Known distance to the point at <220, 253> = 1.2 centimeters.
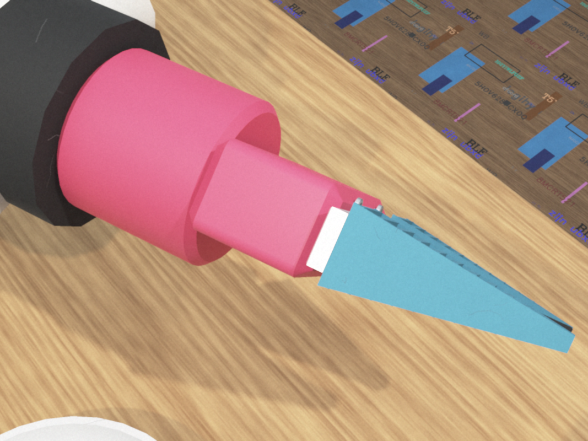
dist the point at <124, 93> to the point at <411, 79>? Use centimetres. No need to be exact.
Close to 156 centimeters.
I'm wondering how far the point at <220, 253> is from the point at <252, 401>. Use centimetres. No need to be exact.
My estimate is 11 centimeters.
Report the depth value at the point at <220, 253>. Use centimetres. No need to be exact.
Roughly 31 centimeters. The 1.2 centimeters figure must have the wrong number or unit.
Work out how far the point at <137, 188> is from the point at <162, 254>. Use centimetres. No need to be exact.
Around 16 centimeters.
